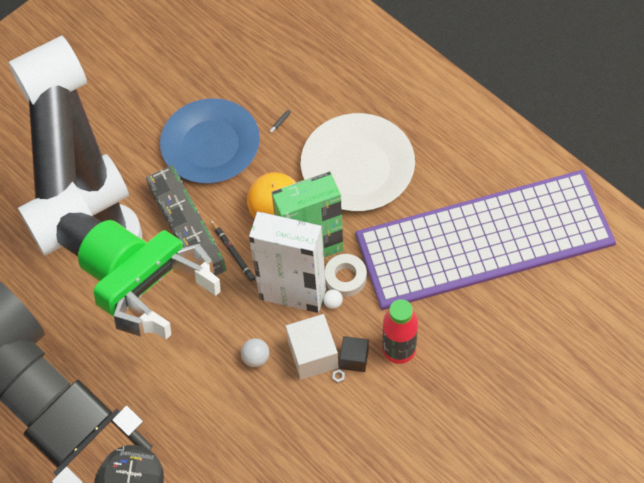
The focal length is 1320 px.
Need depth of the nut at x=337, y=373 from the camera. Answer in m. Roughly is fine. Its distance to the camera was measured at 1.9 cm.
About 1.9 m, going by the photo. Is 1.9 cm a typo?

